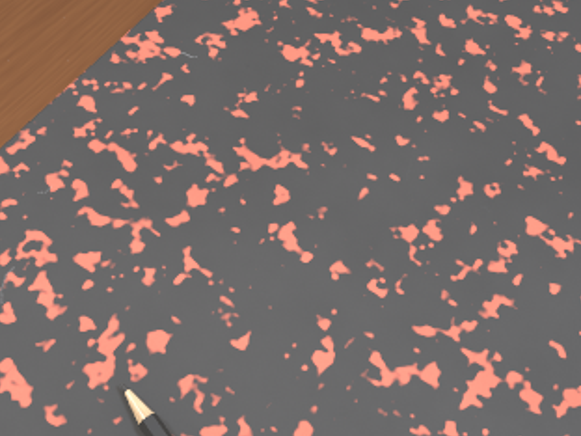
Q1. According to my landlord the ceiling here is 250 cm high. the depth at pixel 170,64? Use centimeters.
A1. About 36.9 cm

